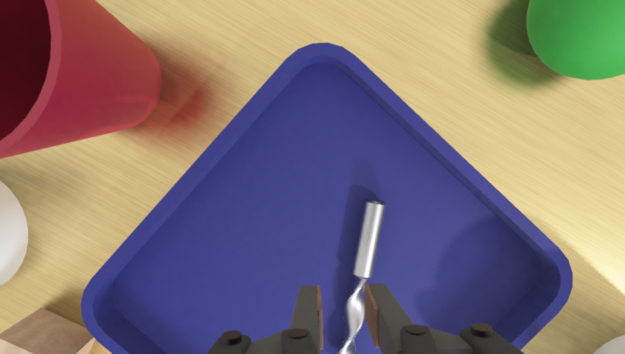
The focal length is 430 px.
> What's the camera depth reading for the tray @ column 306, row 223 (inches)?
9.4 inches.
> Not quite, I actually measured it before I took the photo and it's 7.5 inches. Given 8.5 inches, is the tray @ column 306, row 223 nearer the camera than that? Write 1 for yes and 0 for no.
1
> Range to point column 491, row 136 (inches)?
7.4 inches.
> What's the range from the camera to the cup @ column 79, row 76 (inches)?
4.3 inches.
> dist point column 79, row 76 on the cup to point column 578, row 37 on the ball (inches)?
6.1 inches.
